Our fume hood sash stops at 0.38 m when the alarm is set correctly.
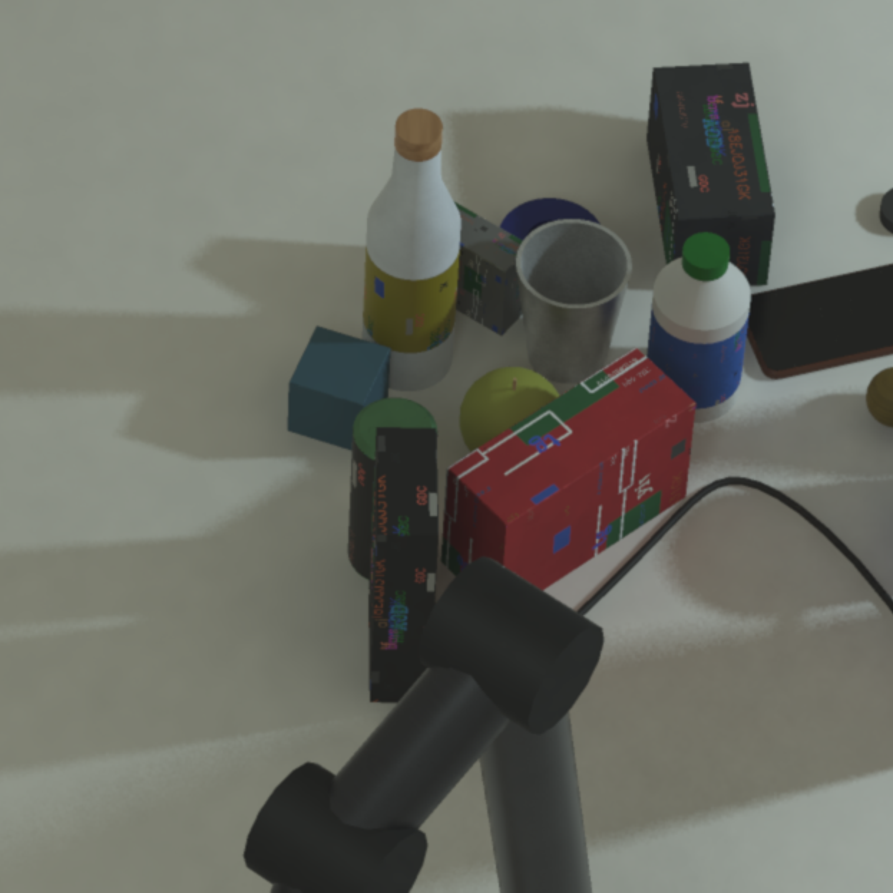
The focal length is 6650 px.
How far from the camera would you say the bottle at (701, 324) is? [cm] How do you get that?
Physical span ≈ 6.2 cm
Edge pixels: (649, 321), (746, 332)
Apparent span = √((746 - 649)² + (332 - 321)²) = 98 px
Distance = focal length · physical span / apparent span = 6650 · 6.2 / 98 = 420.7 cm
